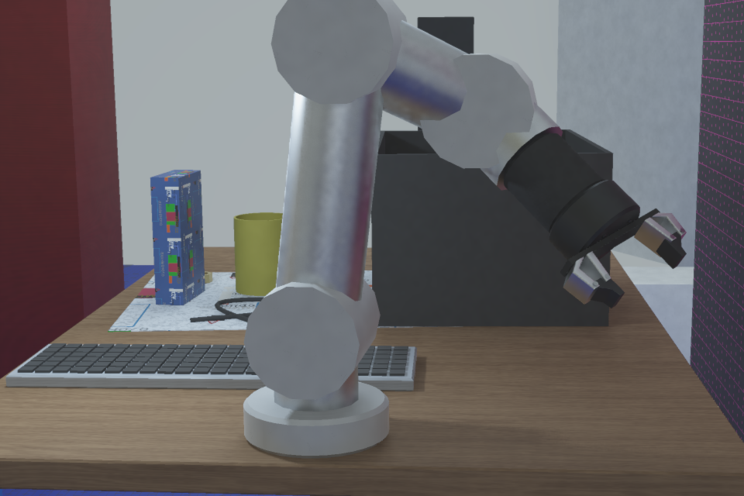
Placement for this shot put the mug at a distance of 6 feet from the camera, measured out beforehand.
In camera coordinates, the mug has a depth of 6 feet.
